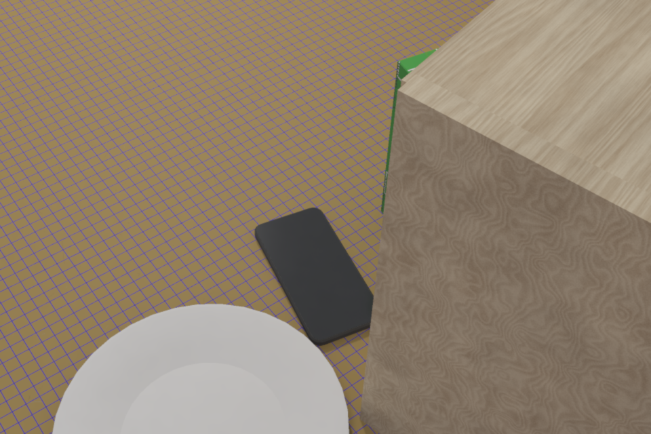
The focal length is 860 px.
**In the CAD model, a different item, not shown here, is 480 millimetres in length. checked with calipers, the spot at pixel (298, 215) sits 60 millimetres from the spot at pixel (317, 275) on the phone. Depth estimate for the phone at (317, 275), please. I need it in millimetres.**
633 millimetres.

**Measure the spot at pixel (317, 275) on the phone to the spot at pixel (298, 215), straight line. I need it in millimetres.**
60 millimetres.

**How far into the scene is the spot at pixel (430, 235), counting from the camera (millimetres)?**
397 millimetres.

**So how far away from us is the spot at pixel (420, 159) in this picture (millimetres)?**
369 millimetres.

